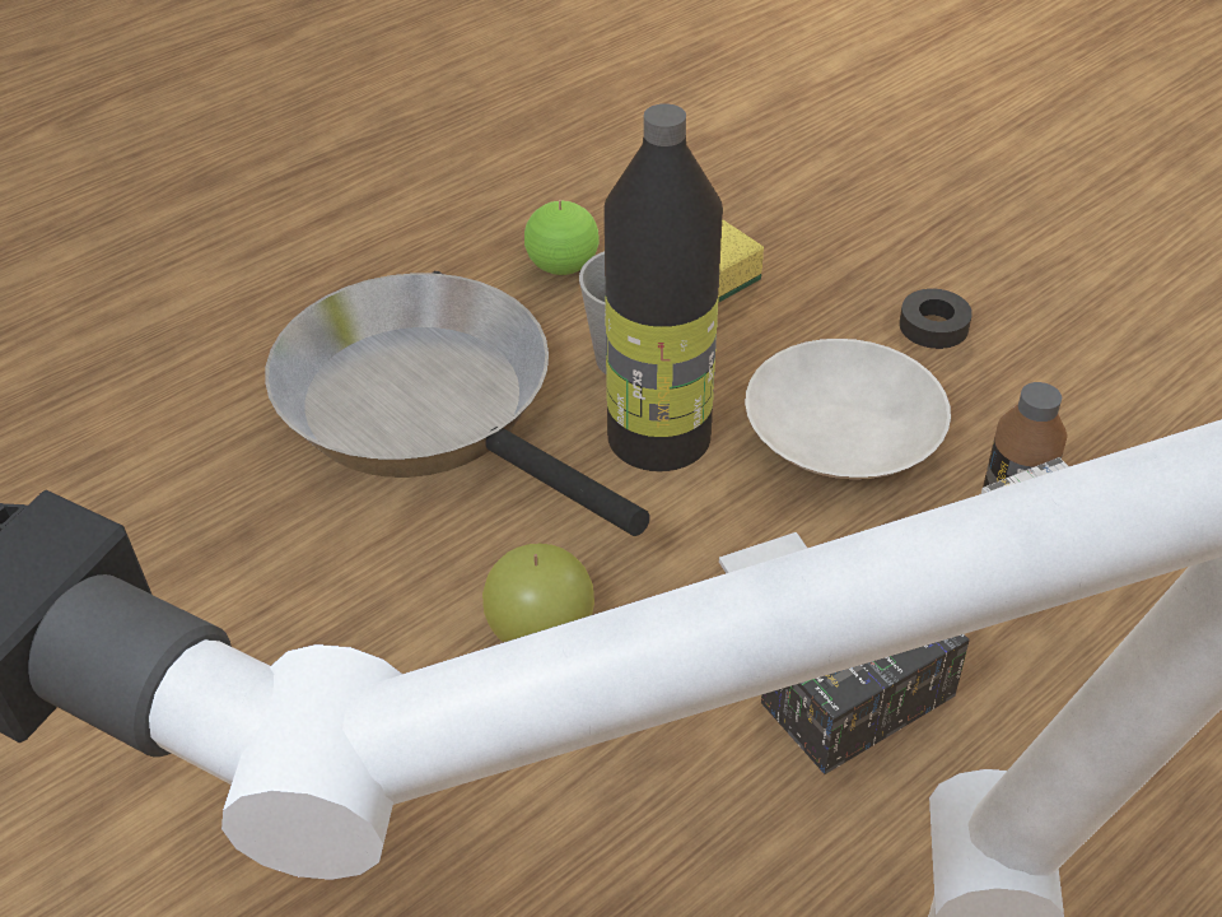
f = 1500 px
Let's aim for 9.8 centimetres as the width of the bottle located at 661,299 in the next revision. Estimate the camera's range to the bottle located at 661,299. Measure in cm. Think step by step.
Real size ≈ 8.5 cm
Opposite edges: (605, 287), (718, 287)
Size in the image = 718 - 605 = 113 px
Depth = focal length * real size / size in the image = 1500 * 8.5 / 113 = 112.8 cm
